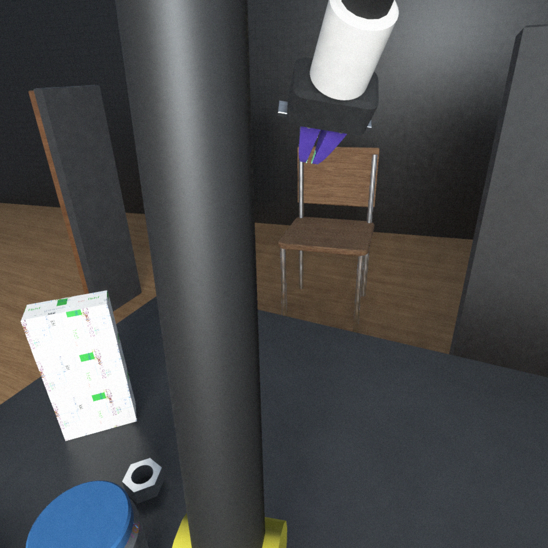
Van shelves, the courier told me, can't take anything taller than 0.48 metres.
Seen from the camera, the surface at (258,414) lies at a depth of 0.18 metres.
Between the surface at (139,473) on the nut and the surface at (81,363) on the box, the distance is 0.15 metres.
